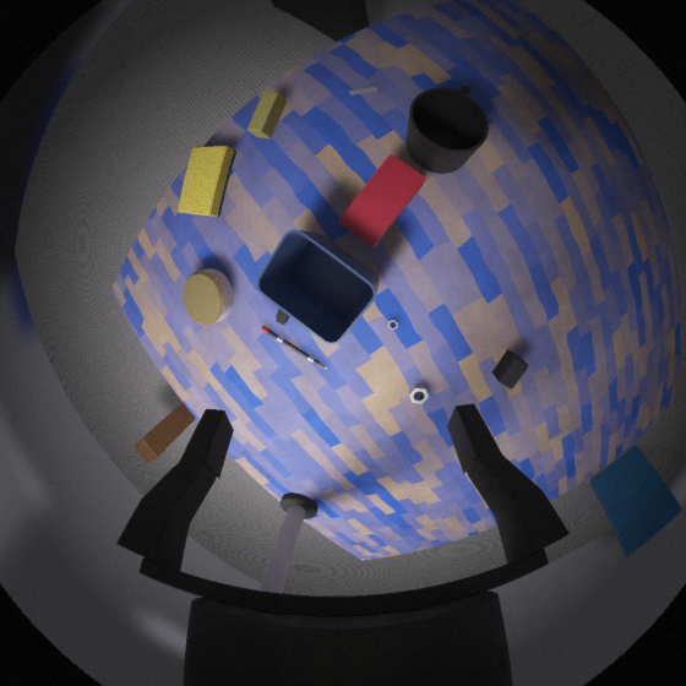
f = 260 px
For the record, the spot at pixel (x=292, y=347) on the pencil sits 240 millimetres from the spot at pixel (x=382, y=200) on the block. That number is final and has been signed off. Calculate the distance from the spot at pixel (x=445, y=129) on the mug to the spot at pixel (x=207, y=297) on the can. 408 millimetres
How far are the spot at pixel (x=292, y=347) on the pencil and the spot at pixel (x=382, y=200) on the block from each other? 240 millimetres
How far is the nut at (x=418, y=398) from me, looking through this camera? The depth is 378 millimetres.
